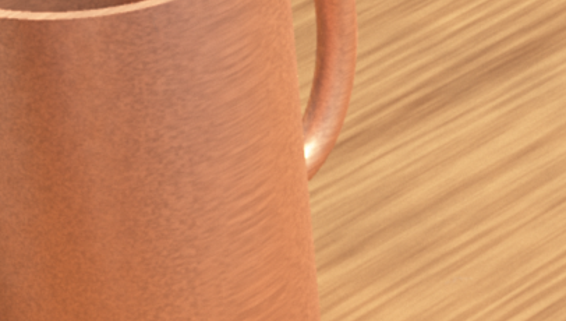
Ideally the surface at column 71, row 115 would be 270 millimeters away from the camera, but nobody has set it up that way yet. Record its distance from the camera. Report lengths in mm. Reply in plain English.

500 millimeters or so.

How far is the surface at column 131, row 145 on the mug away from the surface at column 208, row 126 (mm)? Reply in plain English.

Estimated: 17 millimeters.

